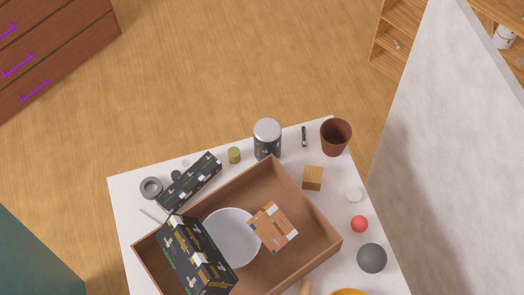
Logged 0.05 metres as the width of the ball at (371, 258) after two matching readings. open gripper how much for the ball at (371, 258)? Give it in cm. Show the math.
Actual size ≈ 5.0 cm, as given
Answer: 5.0 cm
